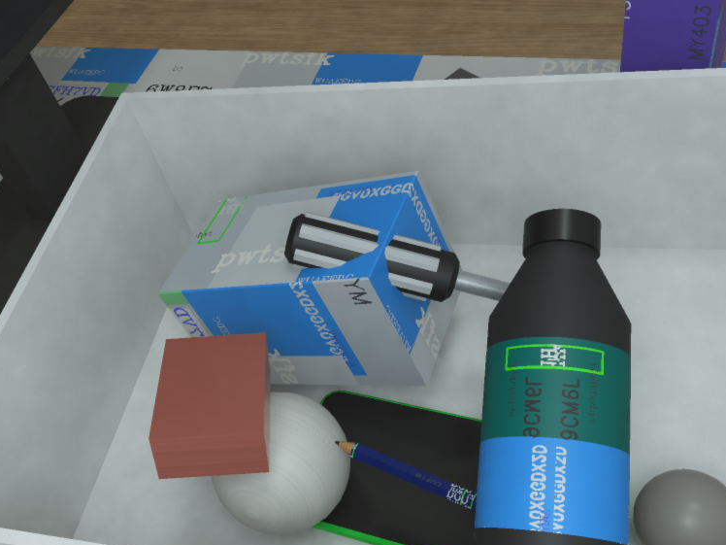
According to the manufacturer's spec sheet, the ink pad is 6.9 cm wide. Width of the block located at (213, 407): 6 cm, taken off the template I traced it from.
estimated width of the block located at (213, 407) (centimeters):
6
